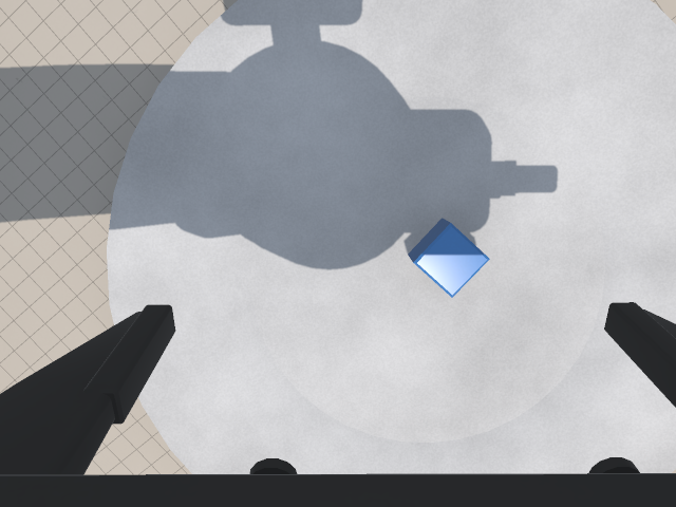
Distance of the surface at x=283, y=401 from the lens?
It's about 19.7 cm away.

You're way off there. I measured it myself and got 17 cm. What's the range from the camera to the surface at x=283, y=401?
17 cm.

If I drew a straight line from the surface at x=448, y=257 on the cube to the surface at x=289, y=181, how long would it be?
I get 5.4 cm.

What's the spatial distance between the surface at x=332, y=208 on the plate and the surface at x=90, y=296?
It comes to 8.7 cm.

